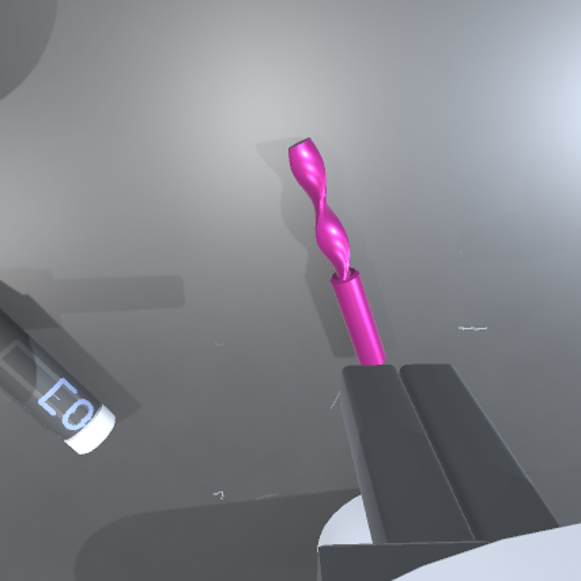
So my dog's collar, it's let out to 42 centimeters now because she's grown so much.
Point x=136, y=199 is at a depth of 14.9 centimeters.
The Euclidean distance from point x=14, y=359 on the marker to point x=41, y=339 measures 1.6 centimeters.
